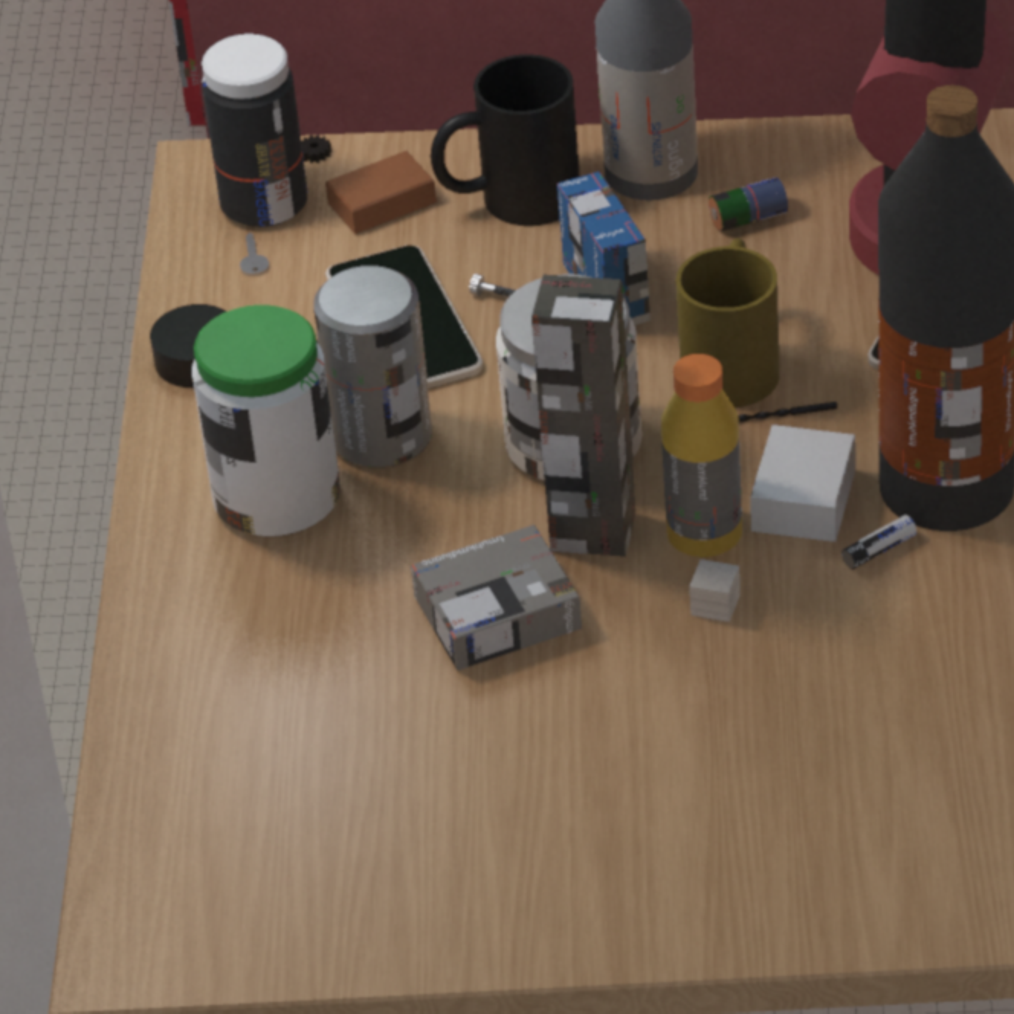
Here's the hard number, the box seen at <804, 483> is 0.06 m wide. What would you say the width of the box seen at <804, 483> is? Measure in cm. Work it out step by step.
Actual size ≈ 6.0 cm (given)
Answer: 6.0 cm
